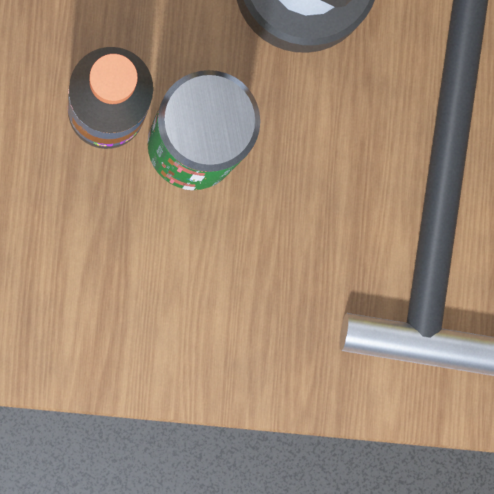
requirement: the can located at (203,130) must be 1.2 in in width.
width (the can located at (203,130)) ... 2.5 in
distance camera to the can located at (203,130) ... 38.6 in
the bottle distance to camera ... 38.2 in
